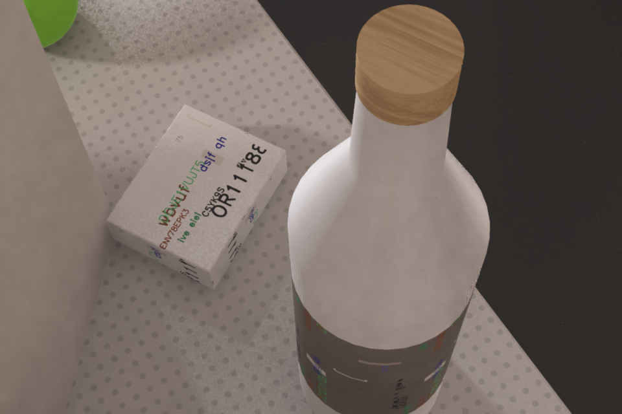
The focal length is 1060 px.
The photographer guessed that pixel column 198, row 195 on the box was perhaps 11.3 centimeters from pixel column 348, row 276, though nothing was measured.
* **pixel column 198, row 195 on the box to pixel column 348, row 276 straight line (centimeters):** 22.5
